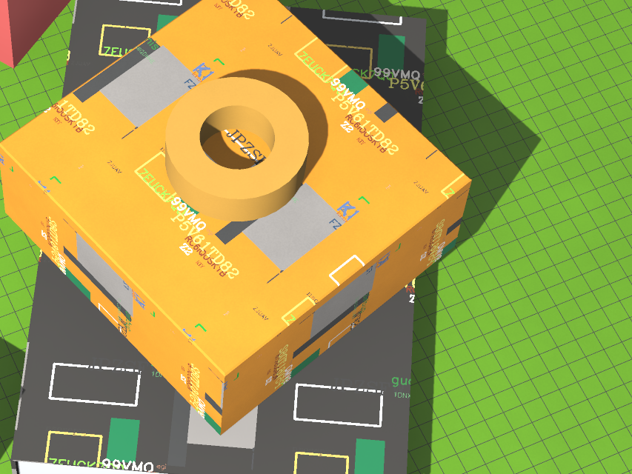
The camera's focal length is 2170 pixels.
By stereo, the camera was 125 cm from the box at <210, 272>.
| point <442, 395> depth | 136 cm. |
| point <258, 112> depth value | 128 cm. |
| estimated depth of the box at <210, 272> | 125 cm. |
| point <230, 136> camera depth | 130 cm. |
